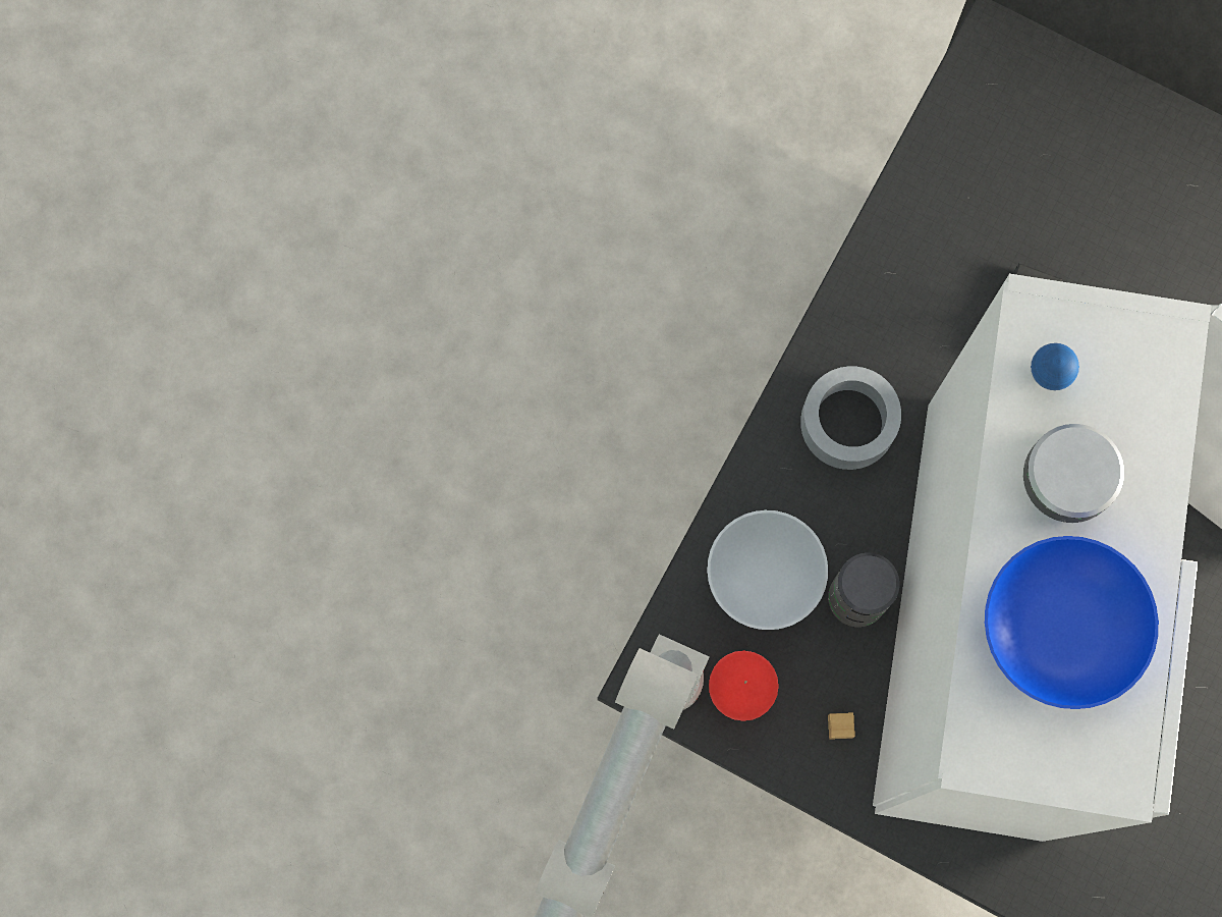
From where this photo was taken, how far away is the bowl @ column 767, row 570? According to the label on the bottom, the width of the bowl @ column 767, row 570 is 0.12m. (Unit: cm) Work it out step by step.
Physical span = 12.0 cm, as given
Endpoints: (708, 570), (827, 570)
Apparent span = 827 − 708 = 119 px
Focal length ≈ 2300 px
Depth = focal length × physical span / apparent span = 2300 × 12.0 / 119 = 231.9 cm
